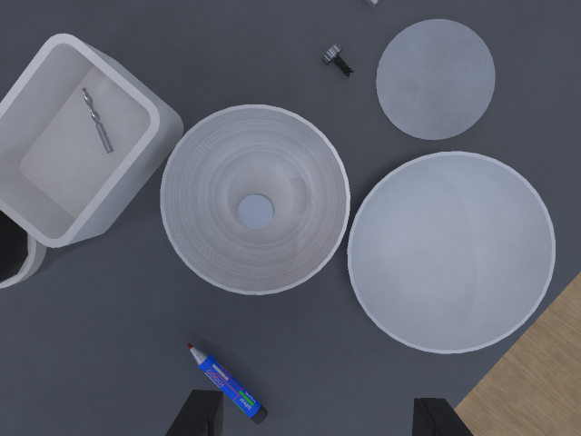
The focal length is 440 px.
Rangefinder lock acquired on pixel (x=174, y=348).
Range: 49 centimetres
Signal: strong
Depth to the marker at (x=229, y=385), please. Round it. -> about 47 centimetres
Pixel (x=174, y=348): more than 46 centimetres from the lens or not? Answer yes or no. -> yes
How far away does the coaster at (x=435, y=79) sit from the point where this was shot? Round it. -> about 44 centimetres
